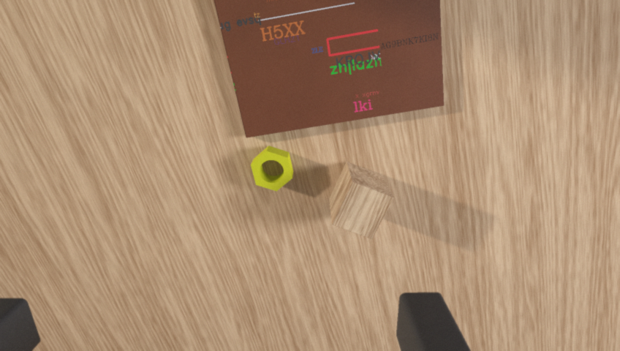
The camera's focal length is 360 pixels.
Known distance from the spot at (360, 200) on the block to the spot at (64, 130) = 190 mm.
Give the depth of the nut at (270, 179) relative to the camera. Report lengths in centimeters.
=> 23.3
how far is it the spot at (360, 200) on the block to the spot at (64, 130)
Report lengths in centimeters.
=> 19
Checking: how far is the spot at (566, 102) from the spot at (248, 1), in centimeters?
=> 19.9
